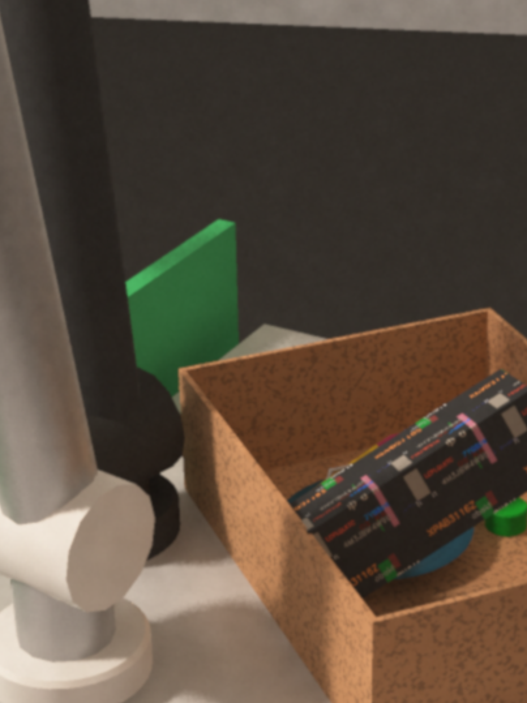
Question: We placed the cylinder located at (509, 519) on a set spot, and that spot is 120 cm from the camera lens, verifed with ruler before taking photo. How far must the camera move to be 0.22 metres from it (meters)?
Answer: 0.98 metres

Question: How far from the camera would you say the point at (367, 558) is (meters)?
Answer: around 1.05 metres

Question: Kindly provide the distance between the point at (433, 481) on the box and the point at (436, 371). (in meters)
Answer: around 0.27 metres

